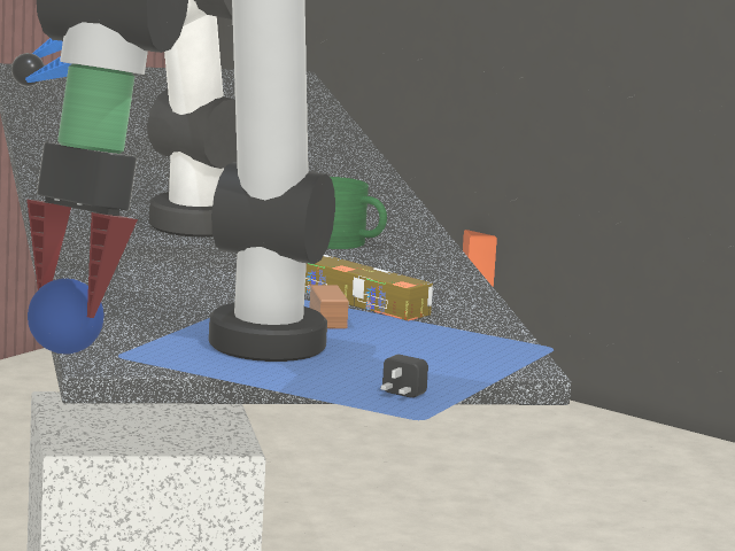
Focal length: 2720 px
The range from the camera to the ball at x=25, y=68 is 11 feet.
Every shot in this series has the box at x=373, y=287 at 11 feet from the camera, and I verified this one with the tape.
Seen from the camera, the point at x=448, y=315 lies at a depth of 11 feet.
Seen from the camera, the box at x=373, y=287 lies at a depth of 11 feet.
